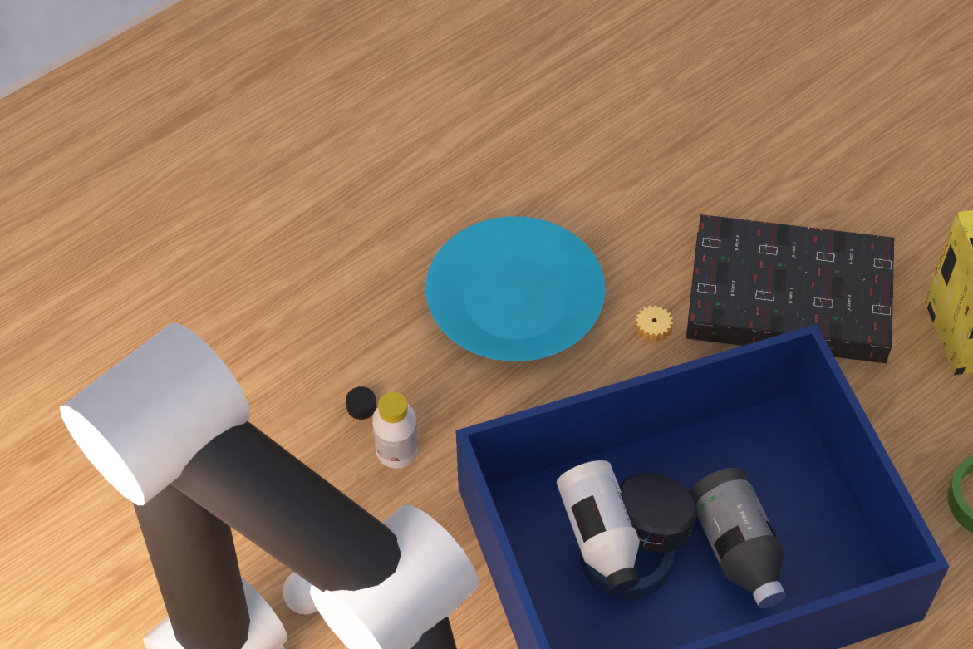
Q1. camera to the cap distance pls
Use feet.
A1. That's 6 ft.

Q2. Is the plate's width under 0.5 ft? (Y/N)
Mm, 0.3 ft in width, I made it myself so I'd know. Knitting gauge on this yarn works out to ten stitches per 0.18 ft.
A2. Y

